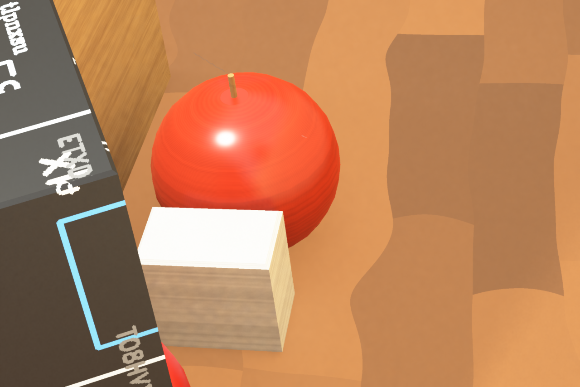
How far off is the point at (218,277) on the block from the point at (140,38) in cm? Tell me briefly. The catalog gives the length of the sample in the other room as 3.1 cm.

Looks like 16.4 cm.

